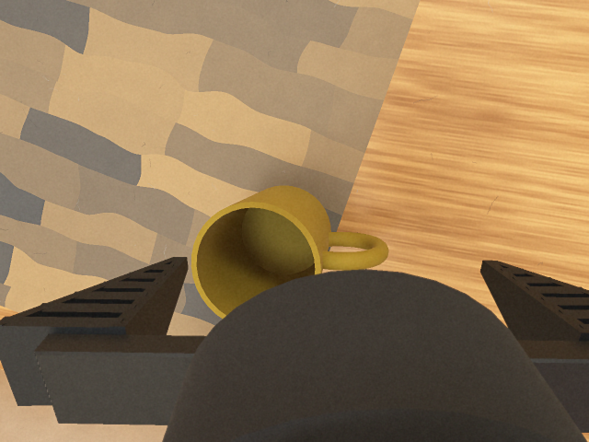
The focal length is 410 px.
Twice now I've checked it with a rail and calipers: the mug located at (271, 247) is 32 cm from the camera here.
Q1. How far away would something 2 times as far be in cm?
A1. Going by the figure you gave, it's 64 cm.

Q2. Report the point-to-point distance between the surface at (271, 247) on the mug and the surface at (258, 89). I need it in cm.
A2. Straight line: 11.9 cm.

